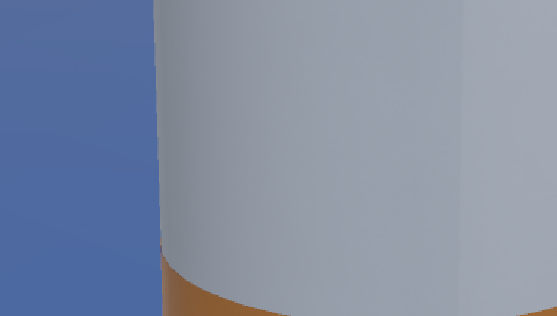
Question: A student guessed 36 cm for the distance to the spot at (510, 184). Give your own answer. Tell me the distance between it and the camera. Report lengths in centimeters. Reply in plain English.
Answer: Estimated at 31.6 cm.

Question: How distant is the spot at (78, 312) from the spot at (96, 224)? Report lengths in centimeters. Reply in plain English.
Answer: 10.4 cm or so.

